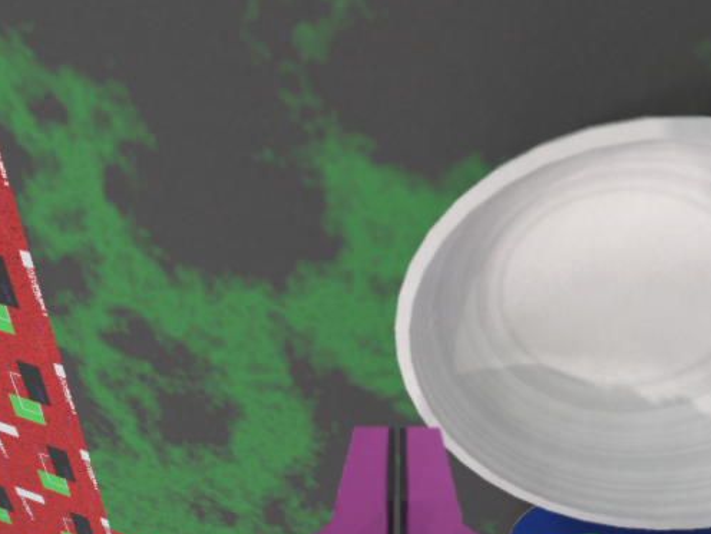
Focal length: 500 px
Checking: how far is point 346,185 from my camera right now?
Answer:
13cm
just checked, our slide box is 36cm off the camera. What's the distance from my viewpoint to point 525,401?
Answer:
13cm
